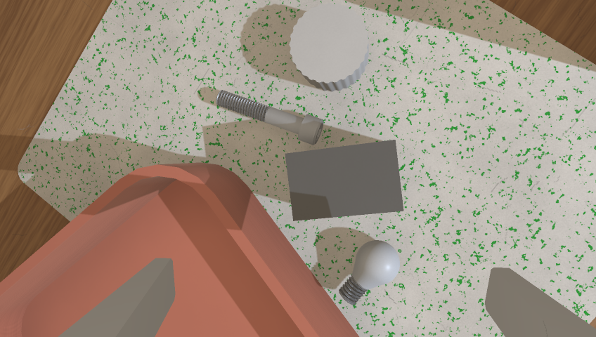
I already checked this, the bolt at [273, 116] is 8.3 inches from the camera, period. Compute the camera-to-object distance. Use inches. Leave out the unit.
8.3

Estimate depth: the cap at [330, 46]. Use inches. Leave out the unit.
7.5

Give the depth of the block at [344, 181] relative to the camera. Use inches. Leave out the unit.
6.8

